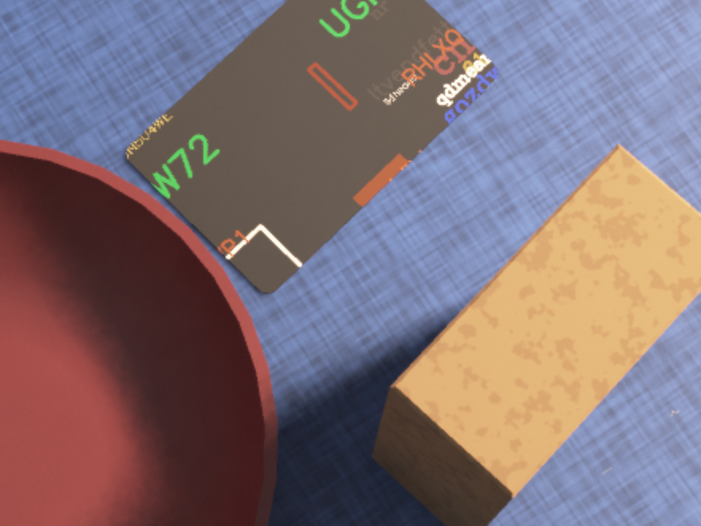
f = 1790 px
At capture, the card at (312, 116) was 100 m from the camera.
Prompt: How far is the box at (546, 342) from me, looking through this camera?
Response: 0.353 m

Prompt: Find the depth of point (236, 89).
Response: 0.464 m

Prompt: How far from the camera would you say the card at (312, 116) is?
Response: It looks closer to 0.463 m, so I'd double-check that 100 m.

